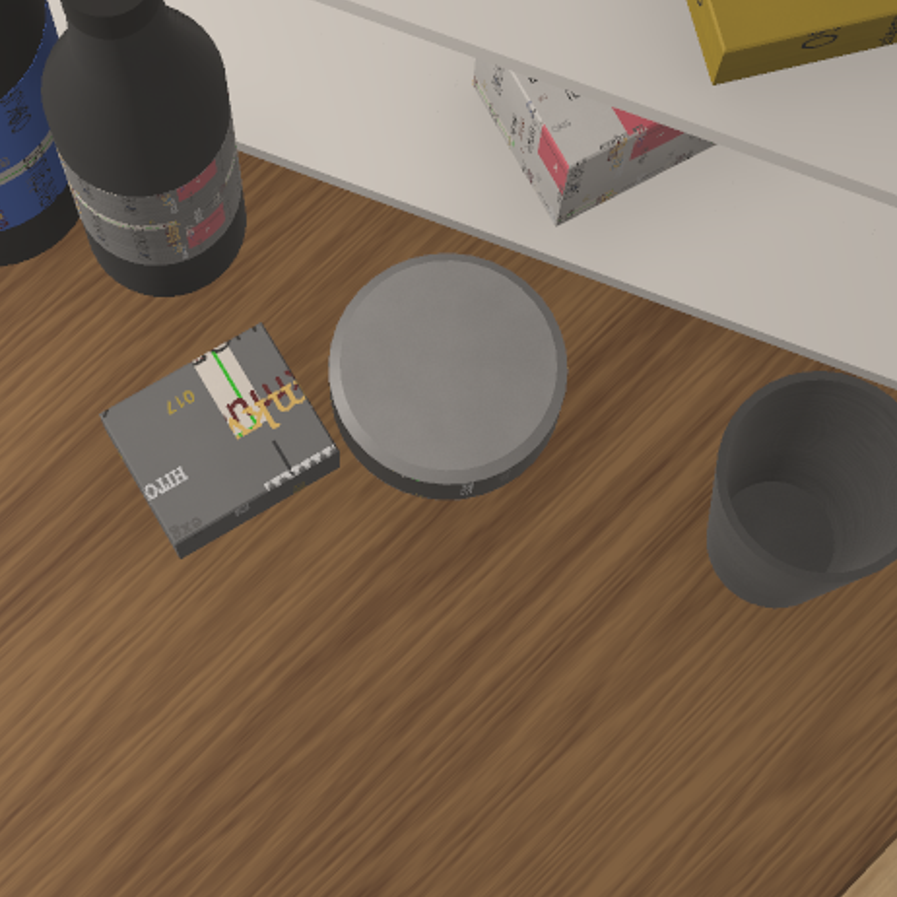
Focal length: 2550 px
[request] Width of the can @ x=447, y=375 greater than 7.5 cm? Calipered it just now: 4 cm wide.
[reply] no
